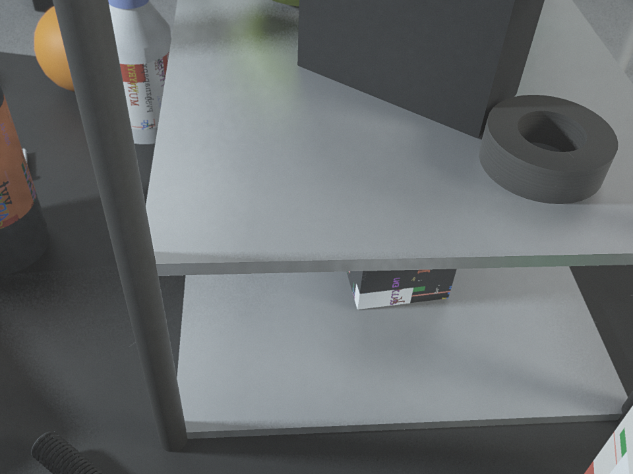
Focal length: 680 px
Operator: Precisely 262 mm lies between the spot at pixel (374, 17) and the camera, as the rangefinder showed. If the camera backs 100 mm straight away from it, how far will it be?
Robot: 362 mm
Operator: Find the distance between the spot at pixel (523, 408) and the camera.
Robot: 305 mm
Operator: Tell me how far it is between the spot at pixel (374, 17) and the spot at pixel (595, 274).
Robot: 201 mm
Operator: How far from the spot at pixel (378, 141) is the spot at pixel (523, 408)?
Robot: 140 mm
